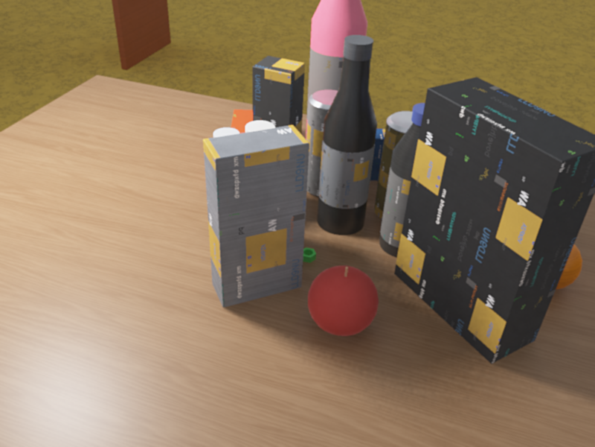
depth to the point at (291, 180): 546 millimeters.
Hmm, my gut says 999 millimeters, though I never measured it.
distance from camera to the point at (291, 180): 546 millimeters.
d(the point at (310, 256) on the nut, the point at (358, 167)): 115 millimeters.
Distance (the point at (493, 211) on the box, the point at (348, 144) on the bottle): 195 millimeters.
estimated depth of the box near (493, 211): 500 millimeters.
